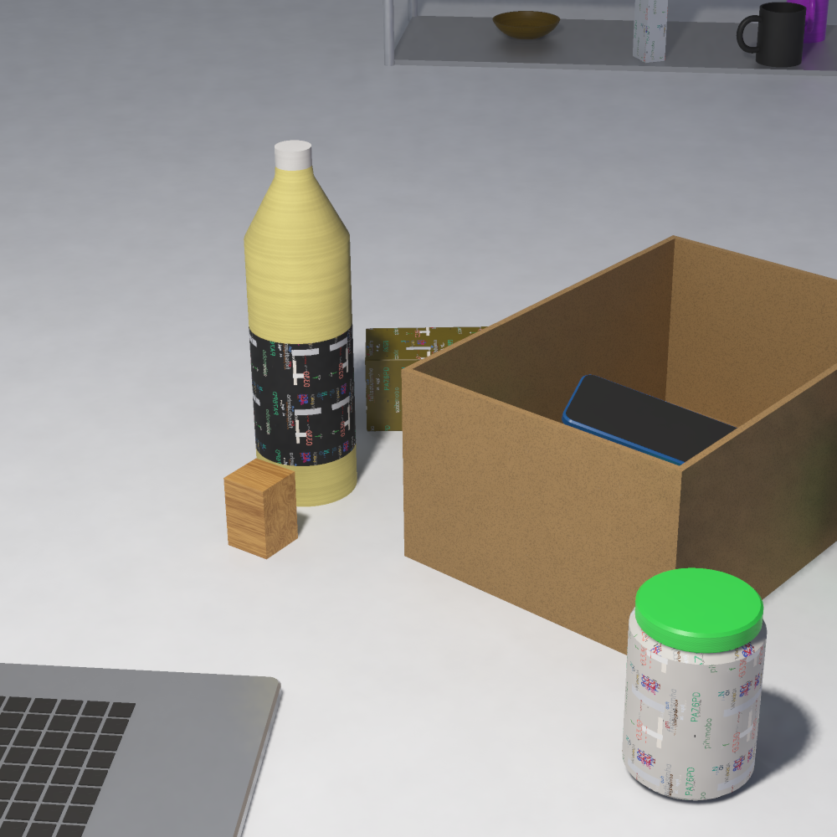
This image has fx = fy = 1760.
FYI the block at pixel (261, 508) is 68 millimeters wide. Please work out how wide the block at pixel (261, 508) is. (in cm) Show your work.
Actual span ~ 6.8 cm (given)
No estimate is needed, so the answer is 6.8 cm.
